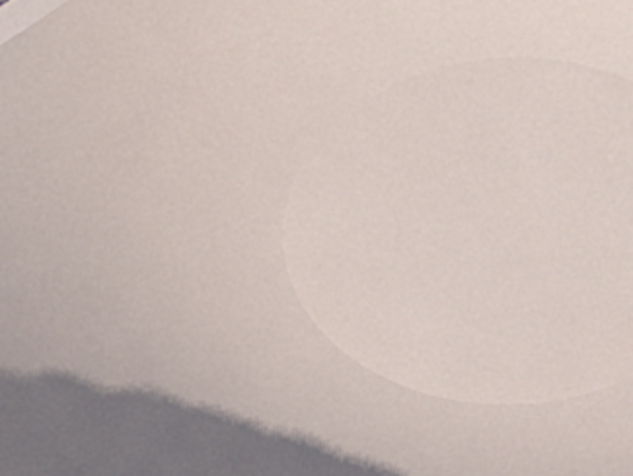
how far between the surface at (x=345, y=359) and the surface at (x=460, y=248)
34 millimetres
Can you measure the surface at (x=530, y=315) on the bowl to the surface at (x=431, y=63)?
55 millimetres
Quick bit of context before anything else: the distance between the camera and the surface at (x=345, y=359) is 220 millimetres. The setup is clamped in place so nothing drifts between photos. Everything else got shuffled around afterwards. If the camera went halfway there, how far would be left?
110 millimetres
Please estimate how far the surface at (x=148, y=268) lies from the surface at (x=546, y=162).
63 millimetres
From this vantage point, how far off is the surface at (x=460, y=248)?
201 millimetres
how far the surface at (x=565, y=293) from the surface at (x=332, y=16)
64 millimetres
